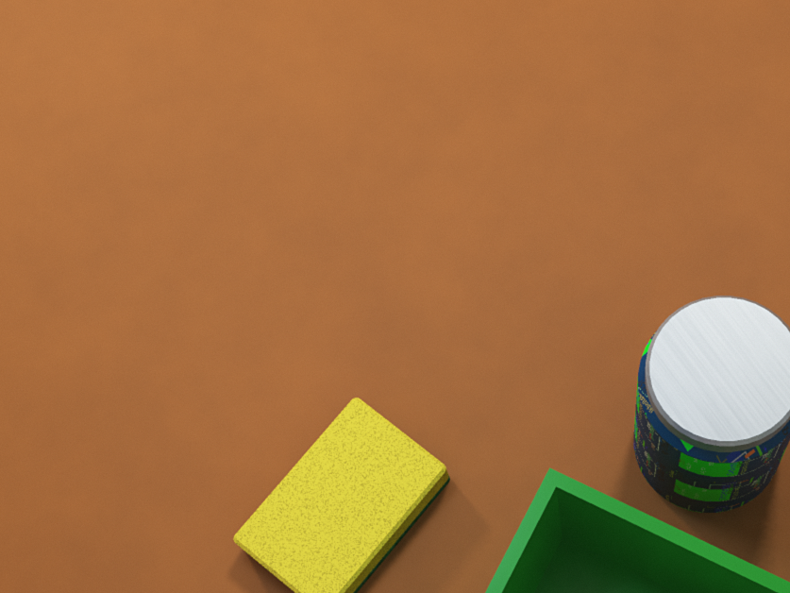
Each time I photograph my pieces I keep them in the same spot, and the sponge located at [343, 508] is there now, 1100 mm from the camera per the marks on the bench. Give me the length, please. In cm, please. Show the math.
Depth = 110.0 cm (your figure)
Edge pixels: (281, 581), (404, 433)
Size in the image = √((404 - 281)² + (581 - 433)²) = 192 px
Focal length ≈ 1490 px
Real size = depth × size in the image / focal length = 110.0 × 192 / 1490 = 14.2 cm
